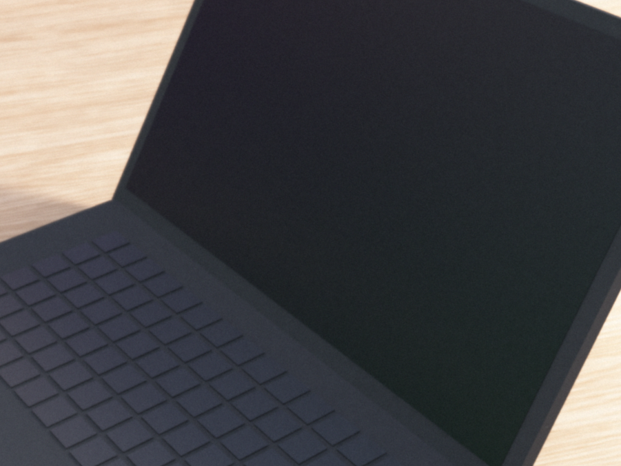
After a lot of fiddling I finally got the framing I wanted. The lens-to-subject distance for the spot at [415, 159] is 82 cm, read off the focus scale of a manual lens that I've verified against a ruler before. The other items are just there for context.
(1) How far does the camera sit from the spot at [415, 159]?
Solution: 82 cm.
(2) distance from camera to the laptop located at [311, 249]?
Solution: Approximately 87 cm.
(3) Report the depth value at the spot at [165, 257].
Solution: Approximately 95.8 cm.
